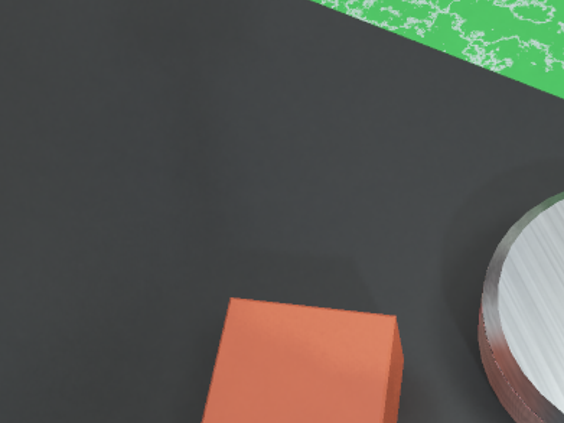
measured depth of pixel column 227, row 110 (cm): 29
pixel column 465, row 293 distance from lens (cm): 23
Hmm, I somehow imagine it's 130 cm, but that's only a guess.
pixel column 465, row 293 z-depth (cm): 23
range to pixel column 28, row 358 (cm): 25
